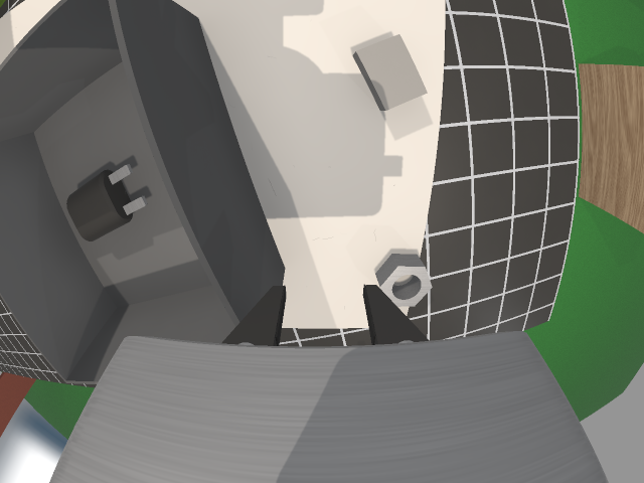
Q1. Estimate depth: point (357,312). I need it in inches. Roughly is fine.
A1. 9 inches

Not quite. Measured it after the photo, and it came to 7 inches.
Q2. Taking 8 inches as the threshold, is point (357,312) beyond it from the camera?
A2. no

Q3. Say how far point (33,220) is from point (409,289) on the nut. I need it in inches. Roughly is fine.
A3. 9 inches

